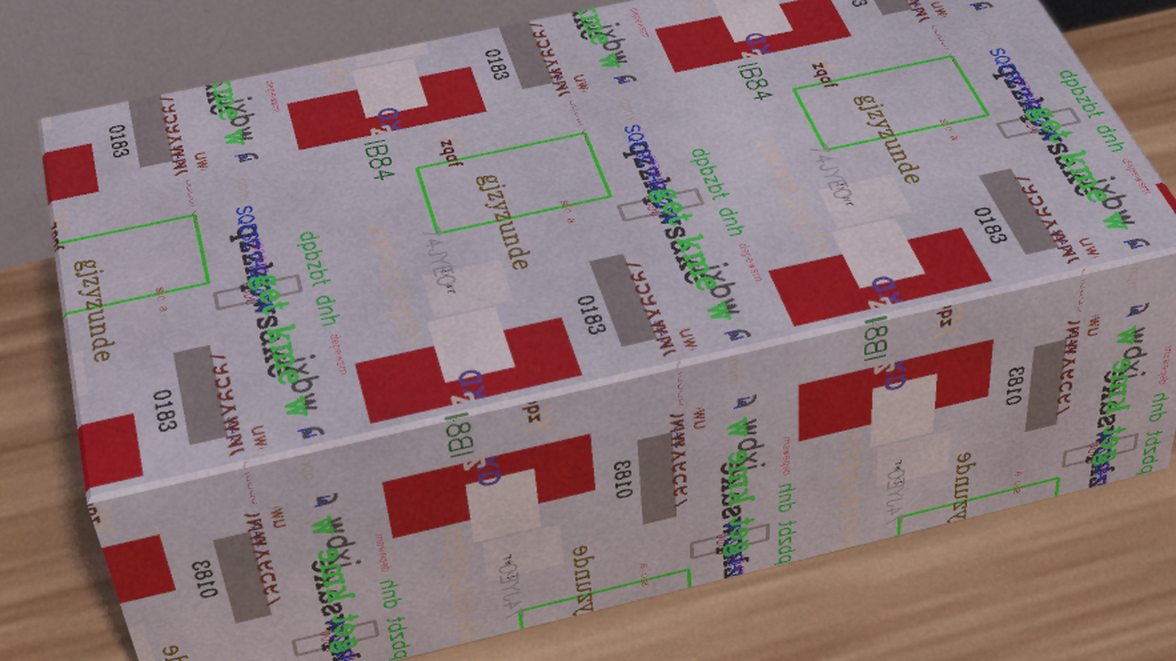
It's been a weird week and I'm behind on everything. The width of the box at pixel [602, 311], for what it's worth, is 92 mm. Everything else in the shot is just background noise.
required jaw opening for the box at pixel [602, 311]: 92 mm
